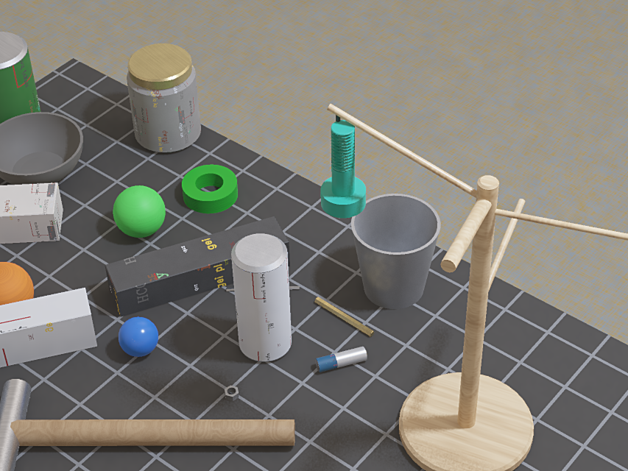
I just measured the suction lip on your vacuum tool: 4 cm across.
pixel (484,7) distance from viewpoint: 333 cm
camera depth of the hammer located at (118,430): 126 cm
